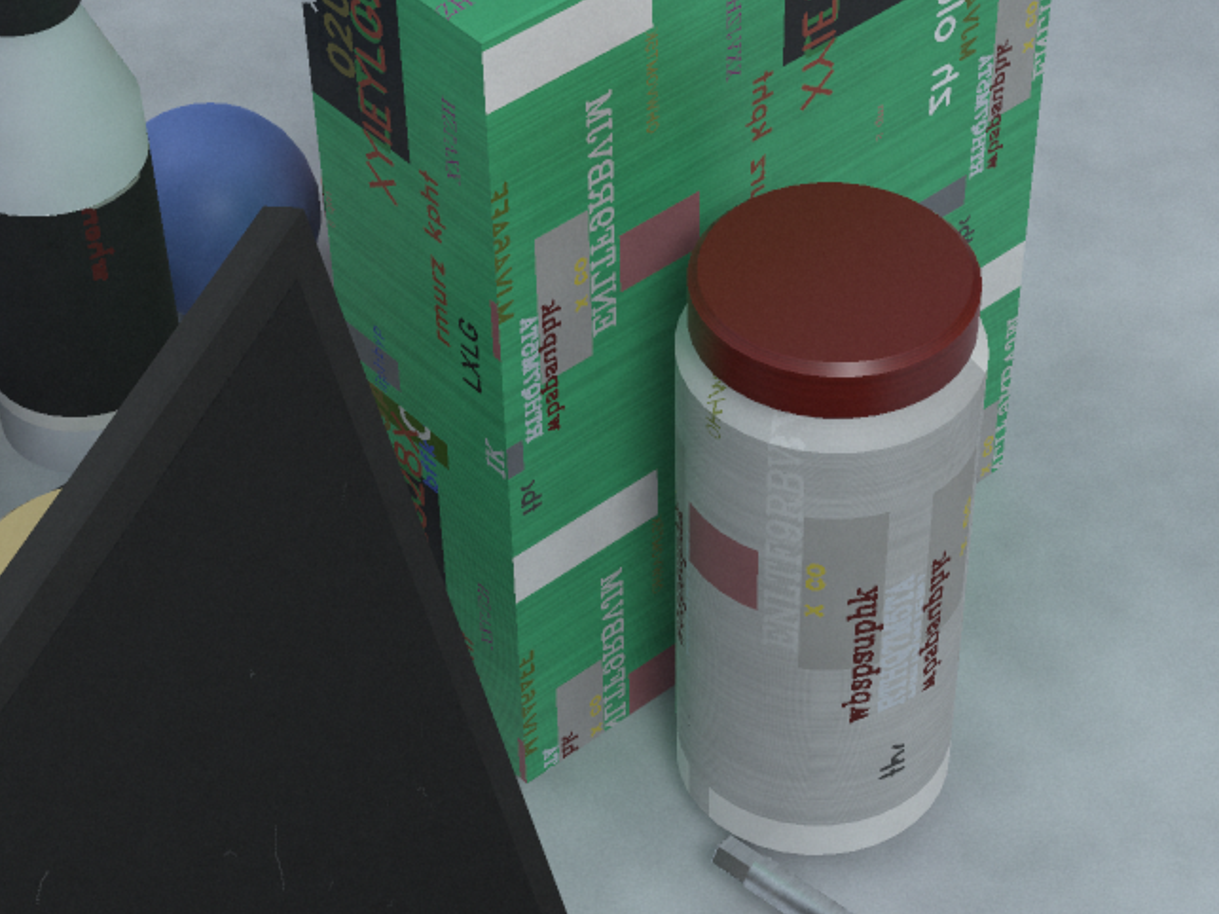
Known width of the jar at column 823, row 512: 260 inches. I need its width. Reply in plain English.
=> It looks closer to 2.4 inches, so I'd double-check that 260 inches.
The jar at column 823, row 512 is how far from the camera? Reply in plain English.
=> I'd estimate 24.3 inches.
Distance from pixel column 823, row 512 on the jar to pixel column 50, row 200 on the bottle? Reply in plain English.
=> Approximately 8.7 inches.
